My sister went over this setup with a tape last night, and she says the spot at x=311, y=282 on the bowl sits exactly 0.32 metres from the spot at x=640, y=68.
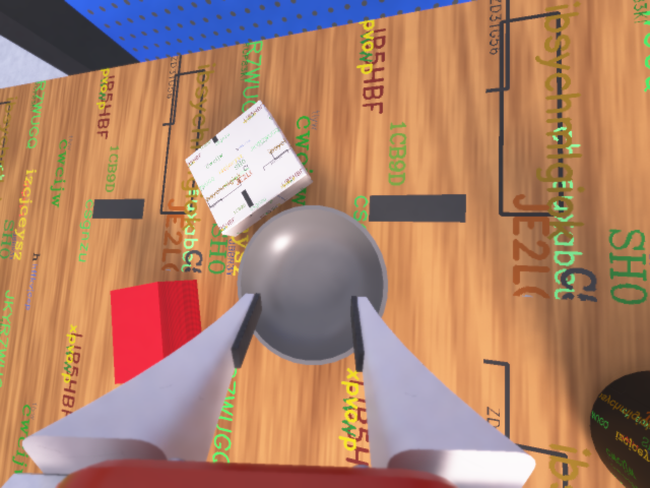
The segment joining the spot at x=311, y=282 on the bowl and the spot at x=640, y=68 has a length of 0.32 metres.
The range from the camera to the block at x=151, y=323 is 0.24 metres.
